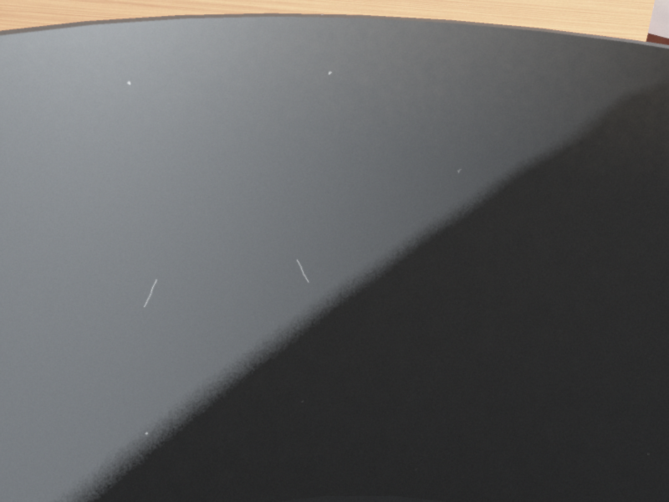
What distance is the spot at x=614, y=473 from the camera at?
20.7 cm
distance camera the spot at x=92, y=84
16 cm
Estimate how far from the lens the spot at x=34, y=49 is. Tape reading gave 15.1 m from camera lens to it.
That 15.1 m doesn't fit this picture. I'd estimate 15.1 cm.
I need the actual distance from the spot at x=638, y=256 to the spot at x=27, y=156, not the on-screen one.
11.7 cm
